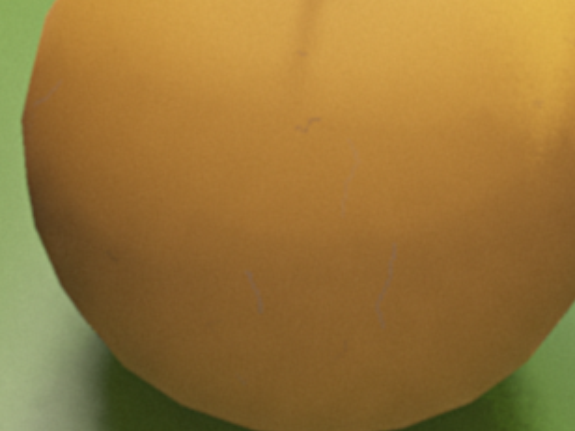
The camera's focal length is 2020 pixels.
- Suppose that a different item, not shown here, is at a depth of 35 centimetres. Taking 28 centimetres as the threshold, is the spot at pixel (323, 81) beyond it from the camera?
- no
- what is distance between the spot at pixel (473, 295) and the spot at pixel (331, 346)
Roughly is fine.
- 2 centimetres
